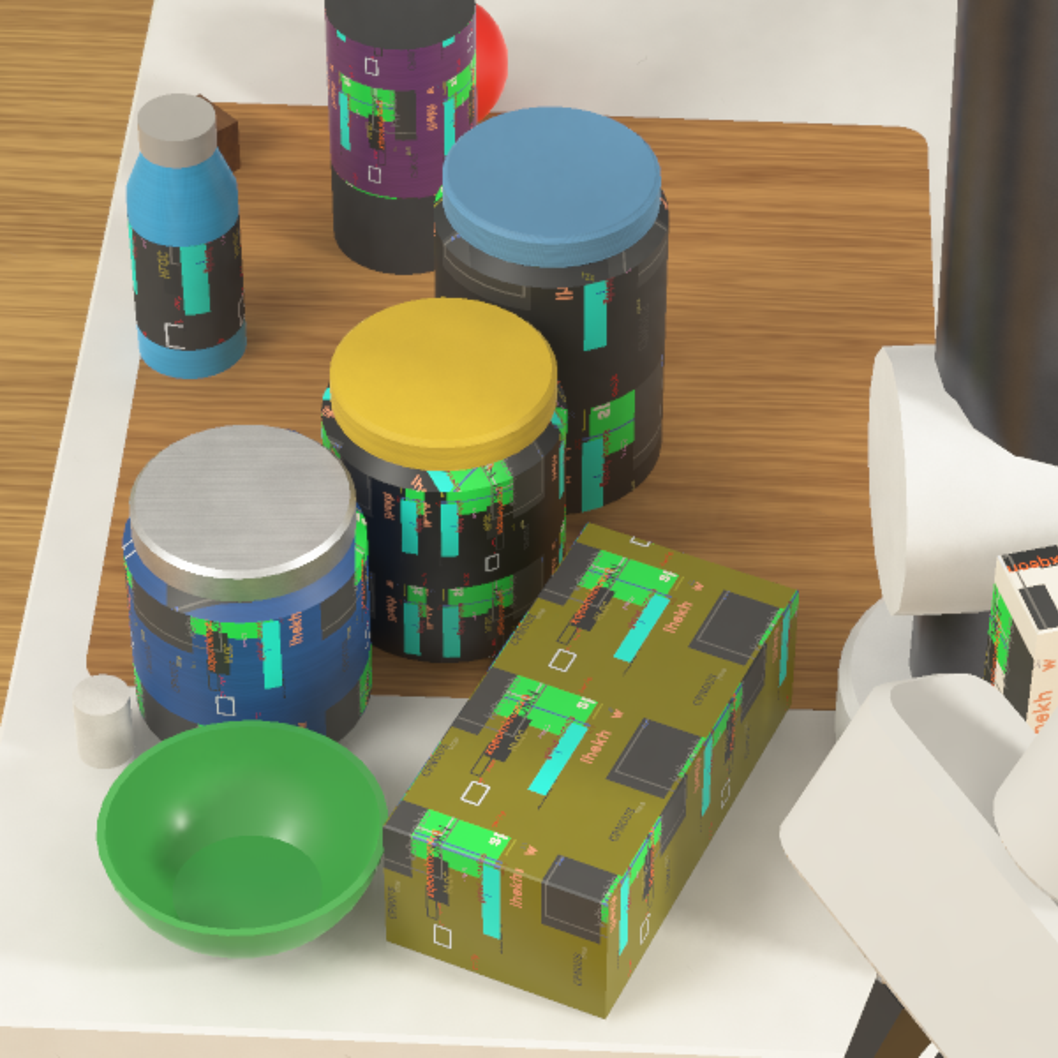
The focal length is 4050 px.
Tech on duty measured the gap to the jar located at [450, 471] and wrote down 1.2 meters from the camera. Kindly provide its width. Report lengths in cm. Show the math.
Distance = 120.0 cm (your figure)
Endpoints: (353, 480), (565, 480)
Size in the image = 565 - 353 = 212 px
True size = distance * size in the image / focal length = 120.0 * 212 / 4050 = 6.3 cm
